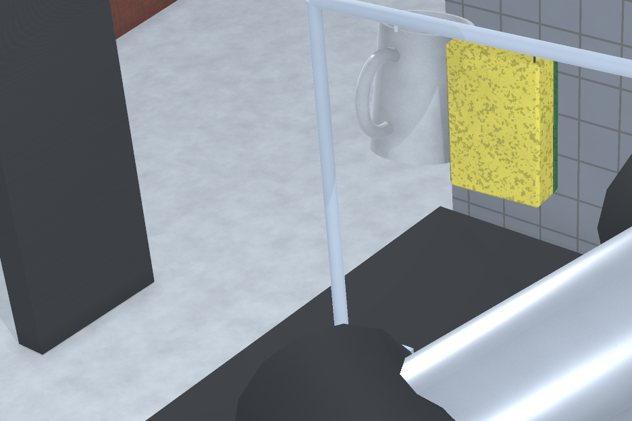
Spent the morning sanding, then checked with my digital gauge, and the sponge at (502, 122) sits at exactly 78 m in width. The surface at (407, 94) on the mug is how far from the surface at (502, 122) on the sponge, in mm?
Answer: about 74mm
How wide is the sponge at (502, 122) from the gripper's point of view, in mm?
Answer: I think there's been a mix-up: it looks like 78mm, not 78 m.
